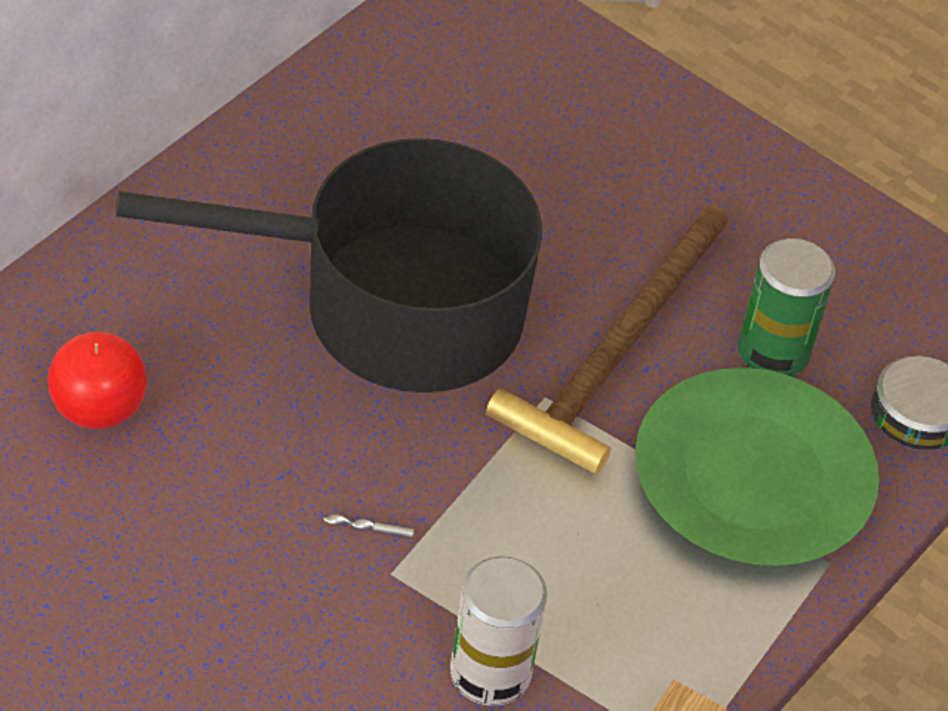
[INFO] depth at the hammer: 2.29 metres
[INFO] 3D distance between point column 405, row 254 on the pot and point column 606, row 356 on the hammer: 0.22 metres
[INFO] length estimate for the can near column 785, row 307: 0.12 metres
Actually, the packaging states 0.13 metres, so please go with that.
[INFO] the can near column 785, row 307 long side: 0.13 metres
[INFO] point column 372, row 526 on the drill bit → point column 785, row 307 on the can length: 0.42 metres
